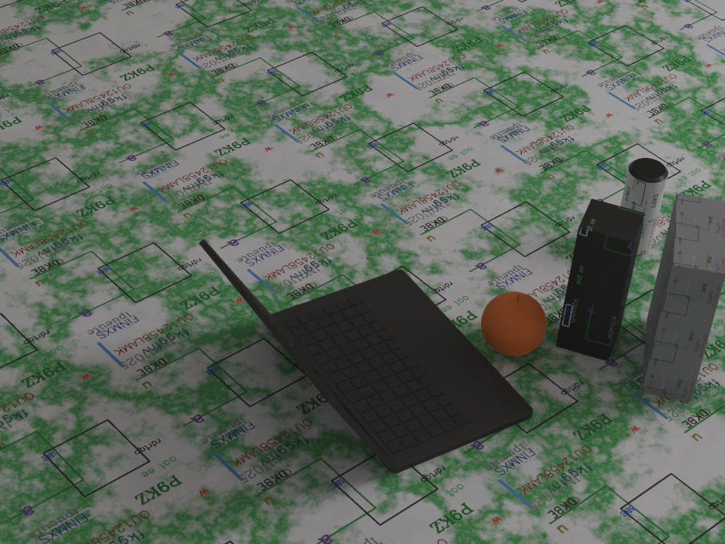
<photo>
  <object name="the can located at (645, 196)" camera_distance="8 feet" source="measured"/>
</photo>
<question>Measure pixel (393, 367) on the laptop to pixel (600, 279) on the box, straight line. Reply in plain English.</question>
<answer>Between pixel (393, 367) on the laptop and pixel (600, 279) on the box, the distance is 1 foot.</answer>
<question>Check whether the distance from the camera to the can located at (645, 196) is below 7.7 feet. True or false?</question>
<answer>False</answer>
